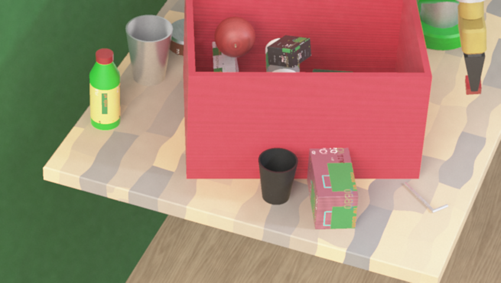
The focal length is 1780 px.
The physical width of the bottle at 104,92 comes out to 5 cm.
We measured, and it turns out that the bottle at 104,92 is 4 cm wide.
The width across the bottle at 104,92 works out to 4 cm.
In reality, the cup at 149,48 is 6 cm wide.
